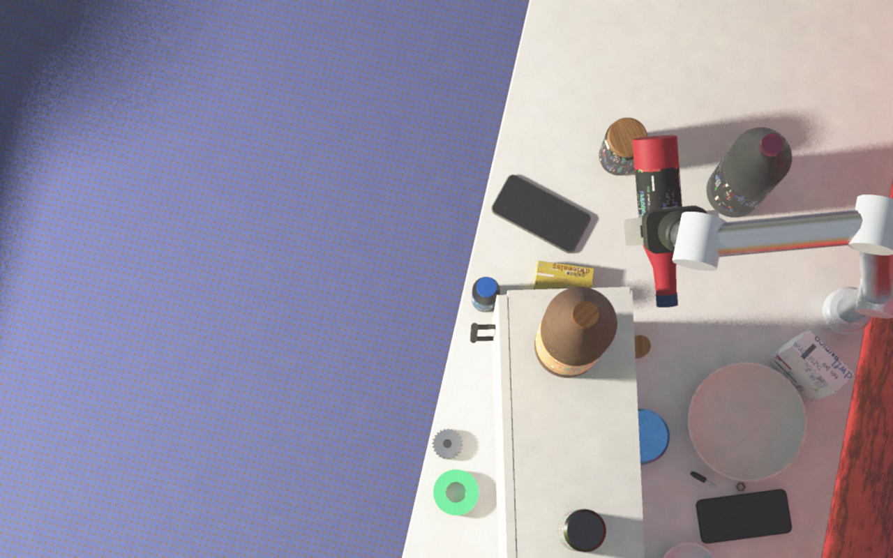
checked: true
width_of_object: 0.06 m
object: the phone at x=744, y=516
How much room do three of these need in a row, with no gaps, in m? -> 0.18 m
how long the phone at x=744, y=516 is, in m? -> 0.12 m
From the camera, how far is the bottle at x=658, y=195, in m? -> 1.89 m
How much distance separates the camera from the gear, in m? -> 2.18 m
